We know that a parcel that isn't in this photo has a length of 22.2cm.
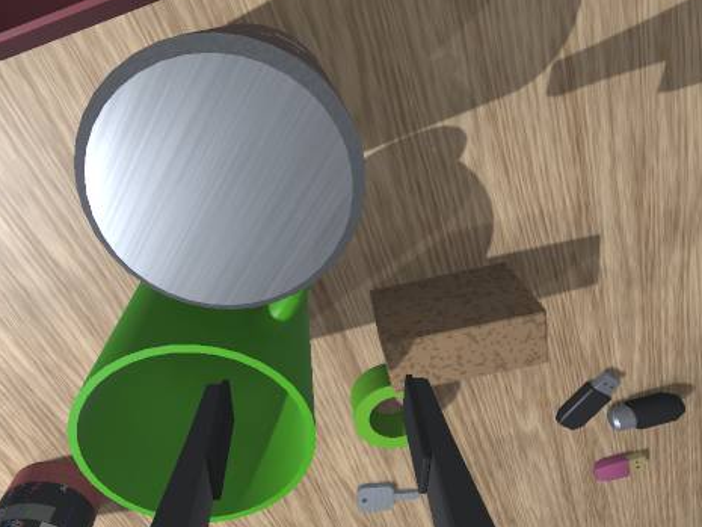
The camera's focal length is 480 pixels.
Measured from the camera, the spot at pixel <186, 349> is 15.2cm away.
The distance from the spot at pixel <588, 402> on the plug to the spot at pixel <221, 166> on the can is 28.7cm.
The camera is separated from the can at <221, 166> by 11.5cm.
